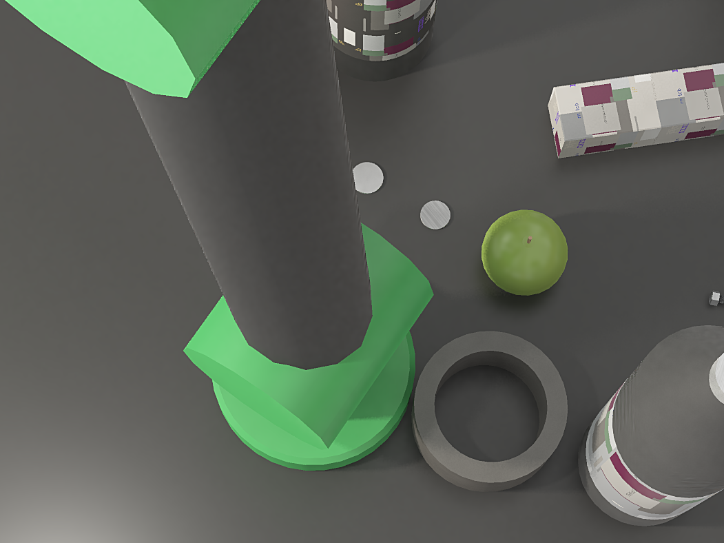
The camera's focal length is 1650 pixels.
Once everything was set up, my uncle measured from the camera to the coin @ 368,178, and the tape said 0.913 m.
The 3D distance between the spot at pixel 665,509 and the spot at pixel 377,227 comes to 0.224 m.
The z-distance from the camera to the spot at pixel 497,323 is 0.894 m.
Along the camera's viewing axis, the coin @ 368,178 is 0.913 m out.
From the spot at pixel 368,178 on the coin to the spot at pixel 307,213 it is 0.366 m.
